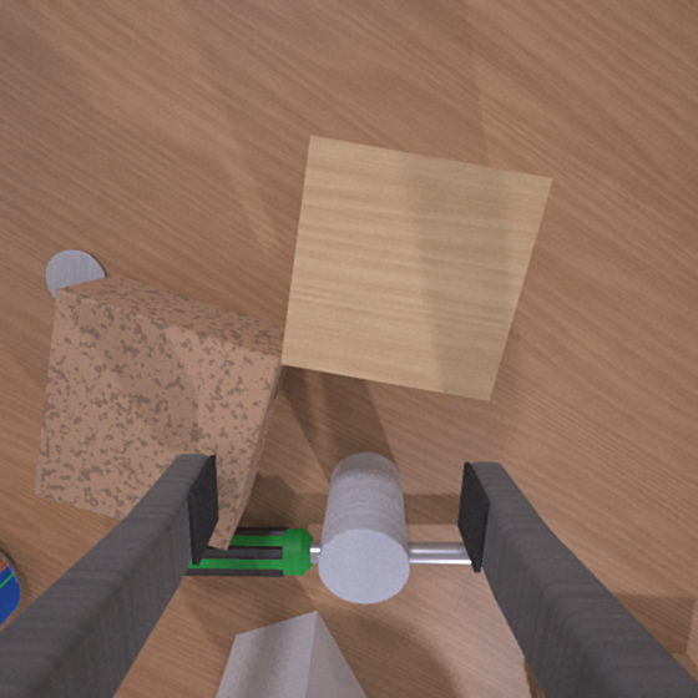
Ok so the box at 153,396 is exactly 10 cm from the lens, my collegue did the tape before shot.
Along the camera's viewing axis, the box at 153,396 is 10 cm out.
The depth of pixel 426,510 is 13 cm.
